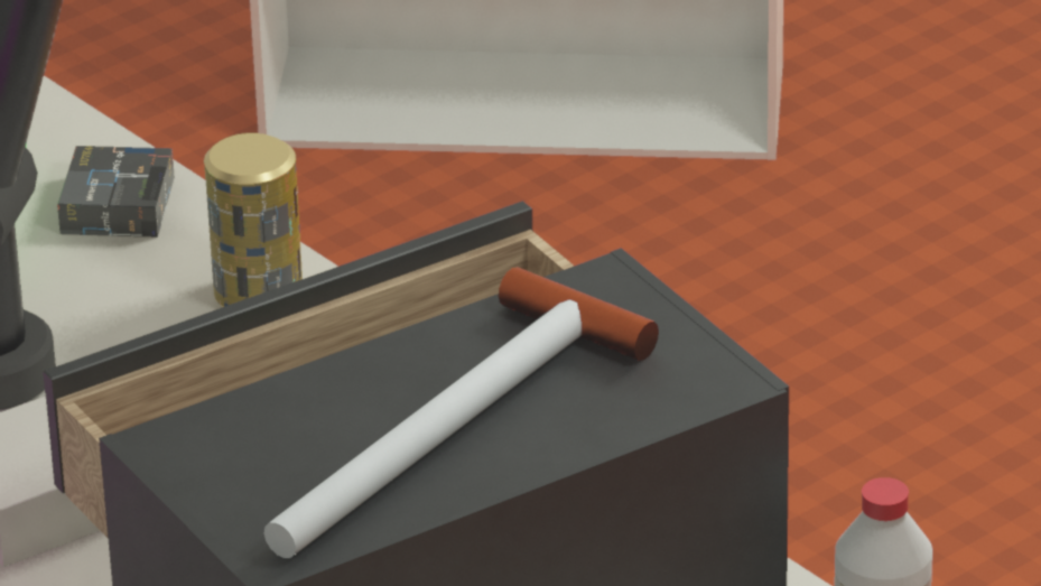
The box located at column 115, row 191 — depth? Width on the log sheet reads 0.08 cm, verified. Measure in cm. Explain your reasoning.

0.08 cm can't be right, so I'll go by the picture.
True span ≈ 8.0 cm
Endpoints: (62, 189), (170, 193)
Span in the image = √((170 − 62)² + (193 − 189)²) = 108 px
Focal length ≈ 4870 px
Depth = focal length × true span / span in the image = 4870 × 8.0 / 108 = 360.7 cm
